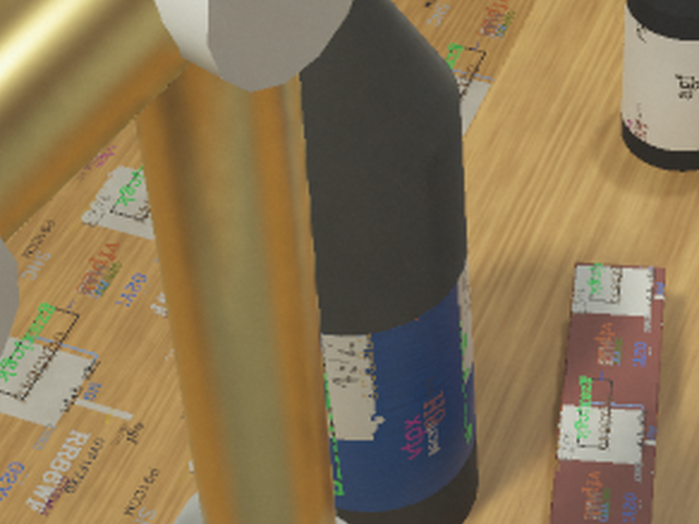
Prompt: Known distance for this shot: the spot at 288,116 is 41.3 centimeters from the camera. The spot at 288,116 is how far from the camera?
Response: 41.3 centimeters

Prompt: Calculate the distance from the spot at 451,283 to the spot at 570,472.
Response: roughly 11.8 centimeters

